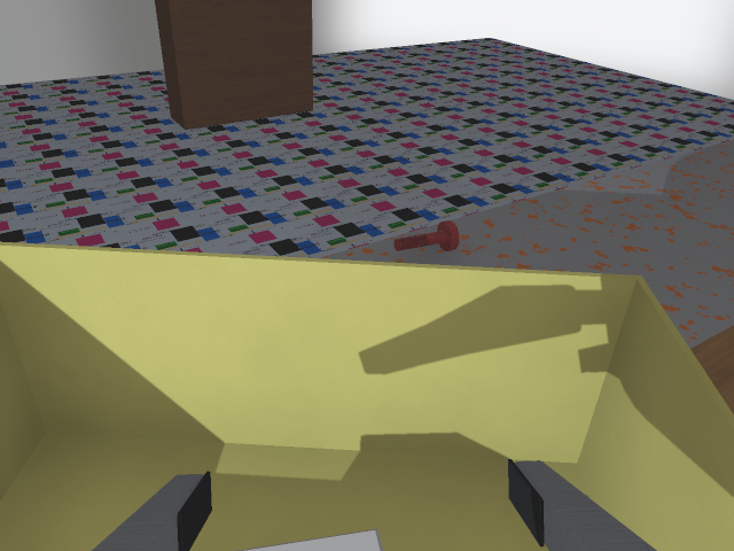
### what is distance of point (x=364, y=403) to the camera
about 22.2 centimeters

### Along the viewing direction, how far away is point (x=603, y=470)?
about 20.7 centimeters

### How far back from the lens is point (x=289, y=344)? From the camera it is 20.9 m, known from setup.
About 20.9 centimeters, going by the photo. Is 20.9 m a typo?

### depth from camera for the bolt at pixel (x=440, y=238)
about 37.2 centimeters

